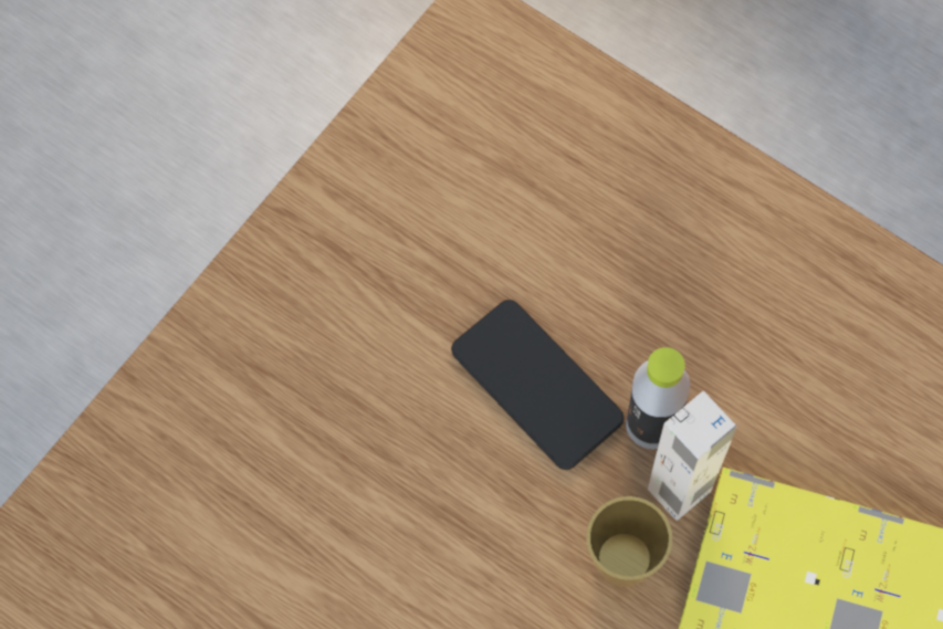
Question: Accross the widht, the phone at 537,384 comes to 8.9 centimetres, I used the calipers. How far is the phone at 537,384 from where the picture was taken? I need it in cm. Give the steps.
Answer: Physical span ≈ 8.9 cm (given)
Opposite edges: (506, 413), (567, 355)
Span in the image = √((567 − 506)² + (413 − 355)²) = 84 px
Focal length ≈ 1520 px
Depth = focal length × physical span ÷ span in the image = 1520 × 8.9 ÷ 84 = 161.0 cm
